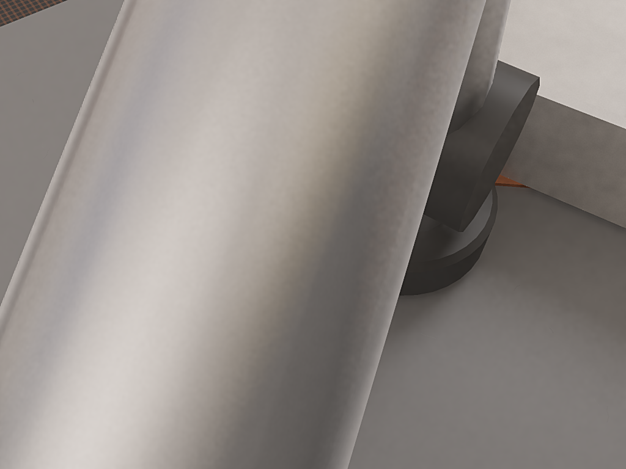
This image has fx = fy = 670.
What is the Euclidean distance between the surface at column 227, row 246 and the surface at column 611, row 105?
0.451 m
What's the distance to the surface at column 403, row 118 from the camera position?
0.105 m
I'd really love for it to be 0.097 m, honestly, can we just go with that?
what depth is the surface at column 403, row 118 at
0.105 m
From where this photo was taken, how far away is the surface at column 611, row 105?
0.472 m
